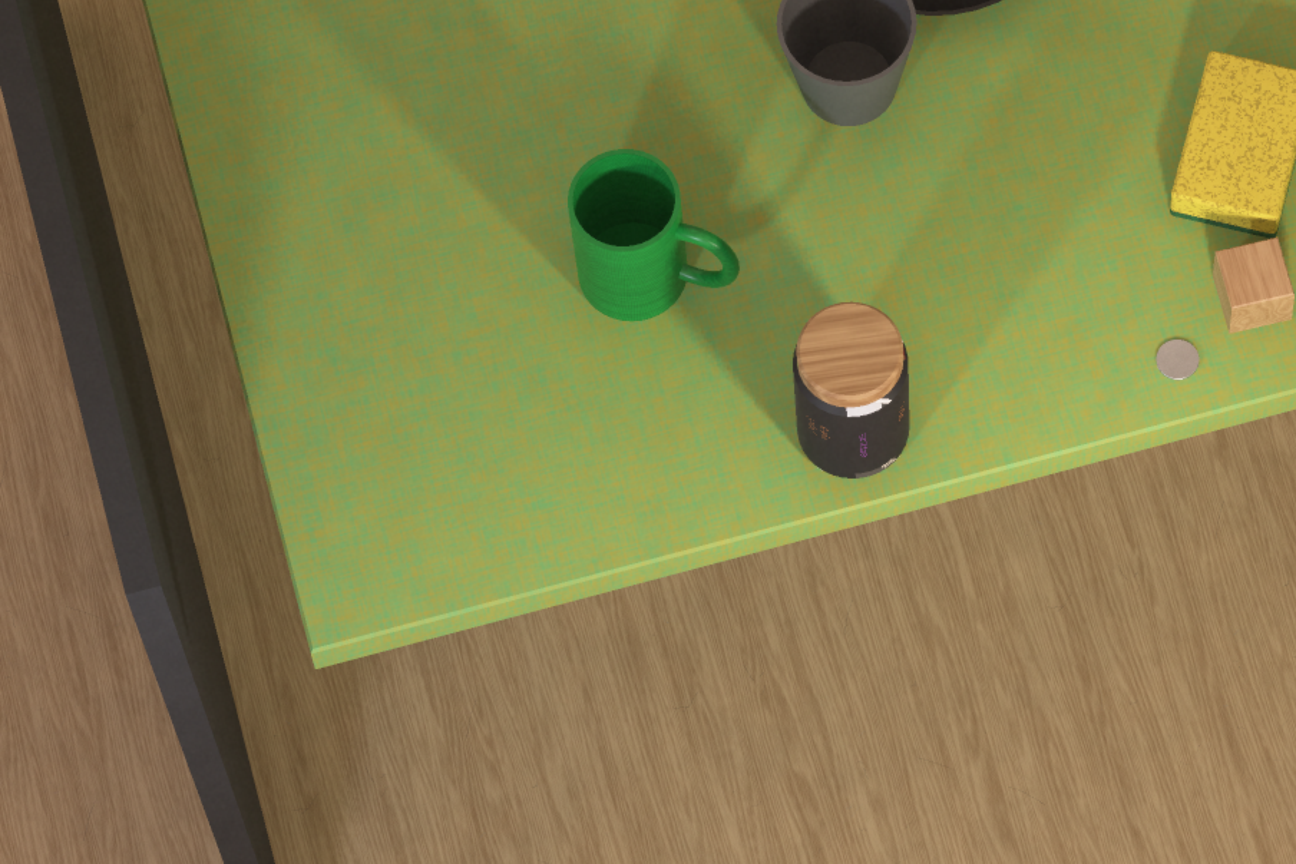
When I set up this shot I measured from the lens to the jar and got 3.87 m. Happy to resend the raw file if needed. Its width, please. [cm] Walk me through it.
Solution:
Depth ≈ 387.0 cm, as given
Edges: (794, 390), (908, 390)
Apparent size = 908 − 794 = 114 px
Focal length ≈ 5830 px
True size = depth × apparent size ÷ focal length = 387.0 × 114 ÷ 5830 = 7.6 cm
